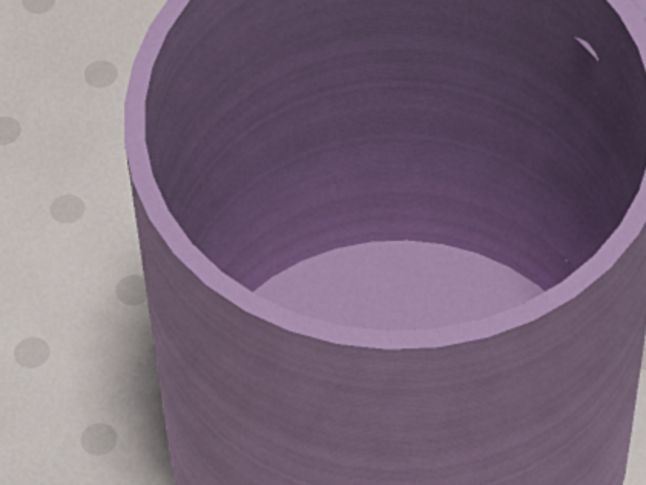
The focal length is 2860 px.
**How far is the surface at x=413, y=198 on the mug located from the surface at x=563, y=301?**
about 11 centimeters

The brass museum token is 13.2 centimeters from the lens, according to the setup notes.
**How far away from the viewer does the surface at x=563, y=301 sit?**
about 40.2 centimeters

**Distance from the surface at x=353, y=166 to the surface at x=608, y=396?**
about 7.7 centimeters

